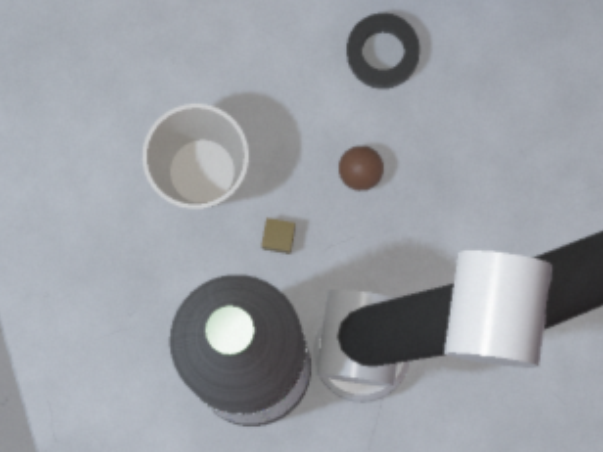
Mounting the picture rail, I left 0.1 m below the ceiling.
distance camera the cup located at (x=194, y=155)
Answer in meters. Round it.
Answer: The depth is 2.1 m.
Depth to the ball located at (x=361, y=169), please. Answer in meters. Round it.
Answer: 2 m from the camera.
